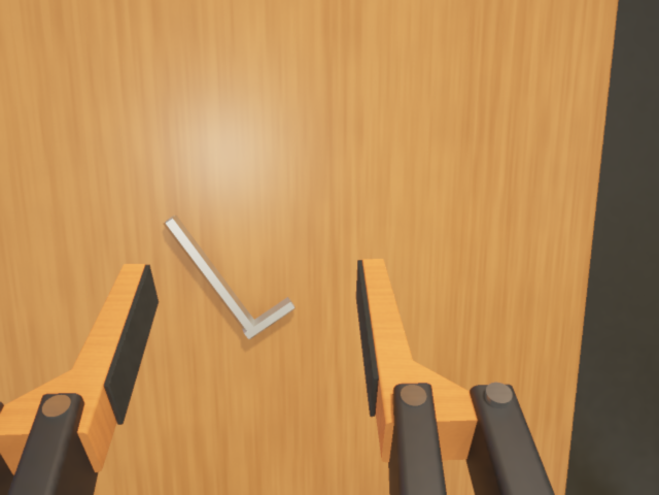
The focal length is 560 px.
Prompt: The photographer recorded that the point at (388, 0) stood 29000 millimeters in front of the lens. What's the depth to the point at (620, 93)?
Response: 1235 millimeters

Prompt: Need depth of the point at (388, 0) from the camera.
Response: About 272 millimeters, going by the photo. Is 29000 millimeters a typo?

